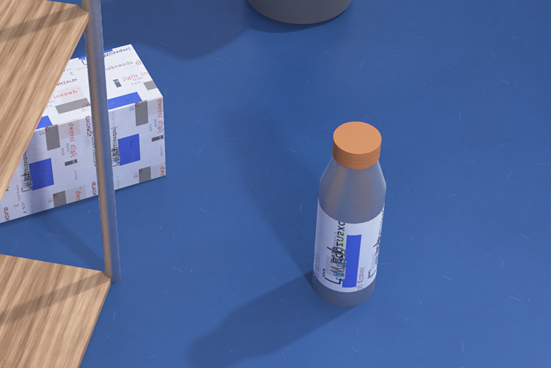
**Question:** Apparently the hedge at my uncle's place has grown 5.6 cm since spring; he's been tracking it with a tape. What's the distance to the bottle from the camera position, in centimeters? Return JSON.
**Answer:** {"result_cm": 86.6}

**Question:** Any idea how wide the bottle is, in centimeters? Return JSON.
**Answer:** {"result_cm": 4.2}

